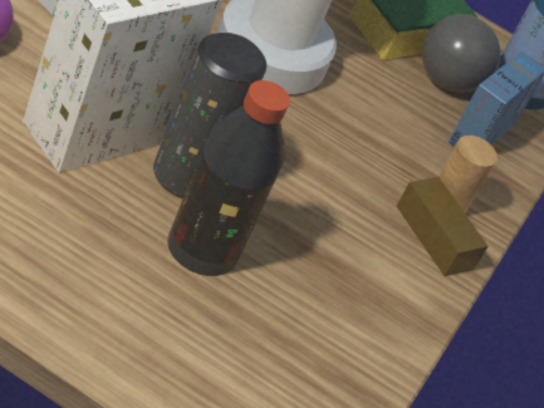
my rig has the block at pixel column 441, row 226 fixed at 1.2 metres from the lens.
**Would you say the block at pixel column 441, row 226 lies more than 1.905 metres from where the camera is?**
nope

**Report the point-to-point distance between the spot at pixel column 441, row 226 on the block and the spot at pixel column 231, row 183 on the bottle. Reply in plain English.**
It comes to 0.211 metres.

